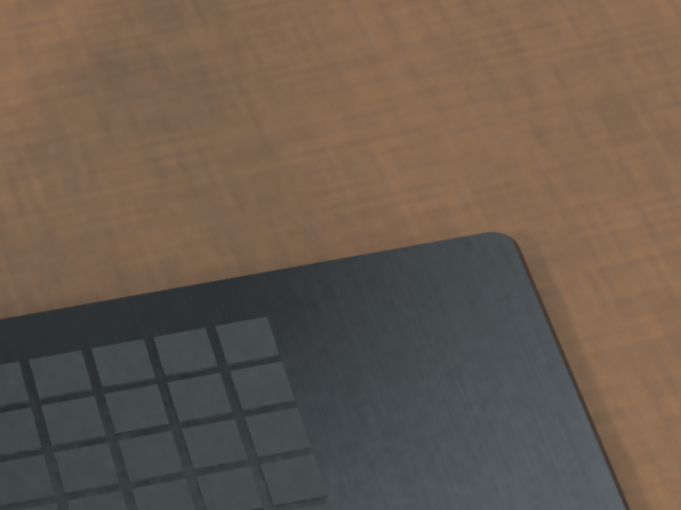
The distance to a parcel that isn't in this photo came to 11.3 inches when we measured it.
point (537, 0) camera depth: 45.2 inches
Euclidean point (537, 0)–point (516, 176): 3.4 inches
